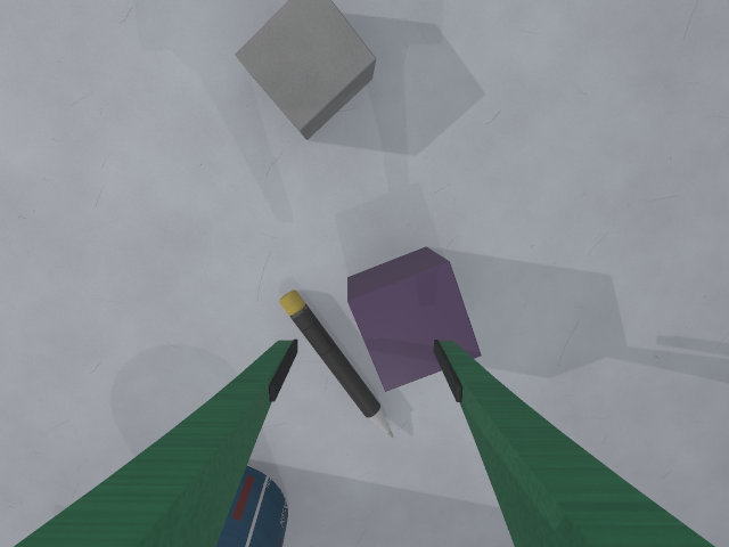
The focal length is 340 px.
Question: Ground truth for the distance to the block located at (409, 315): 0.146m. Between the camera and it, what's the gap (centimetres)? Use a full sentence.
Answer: Along the camera's viewing axis, the block located at (409, 315) is 14.6 centimeters out.

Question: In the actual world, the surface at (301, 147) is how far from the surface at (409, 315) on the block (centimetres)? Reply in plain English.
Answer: Straight-line distance, the surface at (409, 315) on the block to the surface at (301, 147): 9.9 centimeters.

